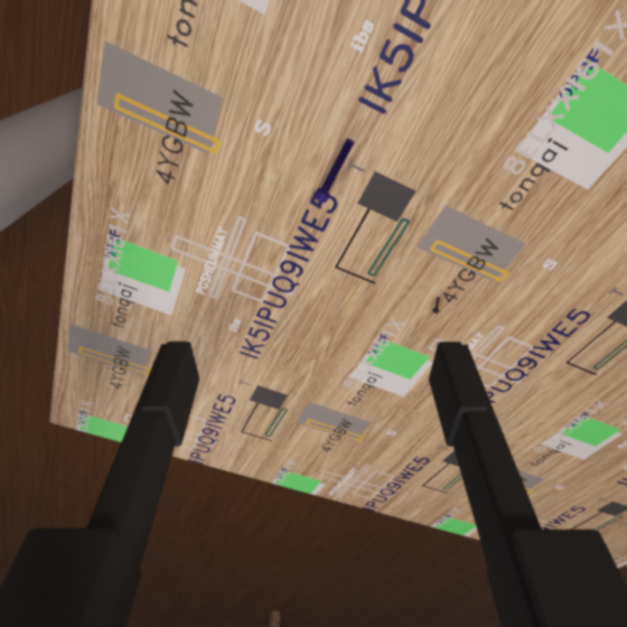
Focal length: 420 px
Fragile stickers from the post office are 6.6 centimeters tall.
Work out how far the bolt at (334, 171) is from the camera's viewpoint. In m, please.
About 0.349 m.
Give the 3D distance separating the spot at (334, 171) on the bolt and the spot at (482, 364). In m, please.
About 0.287 m.
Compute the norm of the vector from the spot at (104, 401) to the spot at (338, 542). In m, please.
About 2.049 m.
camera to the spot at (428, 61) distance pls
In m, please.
About 0.307 m.
